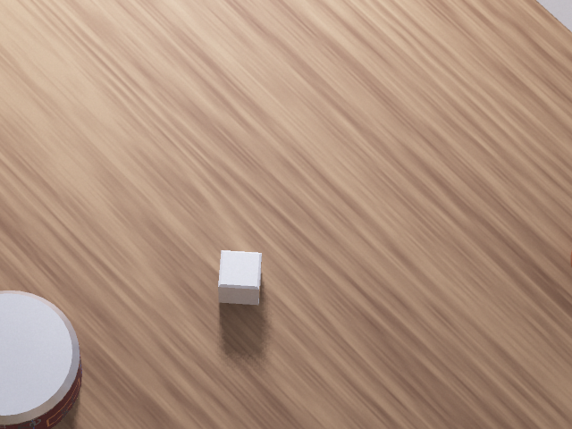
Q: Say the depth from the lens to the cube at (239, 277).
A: Looks like 1.47 m.
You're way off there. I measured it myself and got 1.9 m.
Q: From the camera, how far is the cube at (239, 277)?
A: No need to estimate: it's 1.9 m.
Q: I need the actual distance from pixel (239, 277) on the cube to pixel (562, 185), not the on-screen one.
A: 0.27 m
